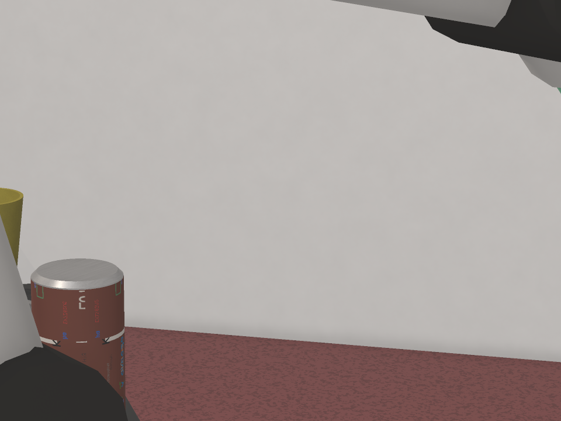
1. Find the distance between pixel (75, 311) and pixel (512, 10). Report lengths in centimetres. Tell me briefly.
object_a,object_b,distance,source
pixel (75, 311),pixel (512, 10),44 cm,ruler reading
The answer is 44 cm.
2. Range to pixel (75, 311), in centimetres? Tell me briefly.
It's 122.3 cm away.
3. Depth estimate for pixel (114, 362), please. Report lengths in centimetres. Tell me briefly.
That's 124.6 cm.
